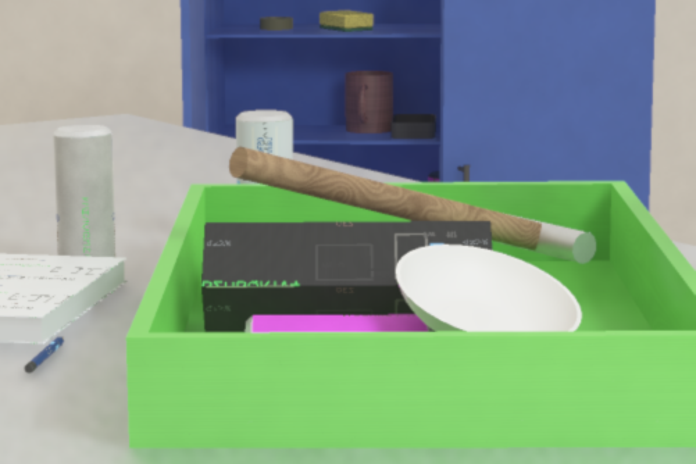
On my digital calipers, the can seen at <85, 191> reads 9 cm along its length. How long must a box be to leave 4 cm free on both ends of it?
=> 17 cm.
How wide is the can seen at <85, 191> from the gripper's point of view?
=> 4 cm.
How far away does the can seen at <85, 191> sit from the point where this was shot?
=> 143 cm.
